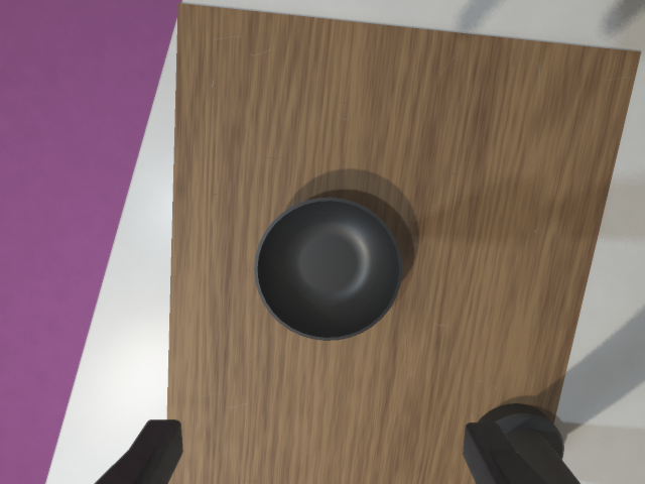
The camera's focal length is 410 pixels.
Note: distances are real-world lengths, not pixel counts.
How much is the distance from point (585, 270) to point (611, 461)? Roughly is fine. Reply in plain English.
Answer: ~0.22 m
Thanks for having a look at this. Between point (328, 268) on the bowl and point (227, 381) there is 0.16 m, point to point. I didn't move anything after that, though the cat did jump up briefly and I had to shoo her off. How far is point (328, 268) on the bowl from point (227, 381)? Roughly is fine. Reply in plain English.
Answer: 0.16 m
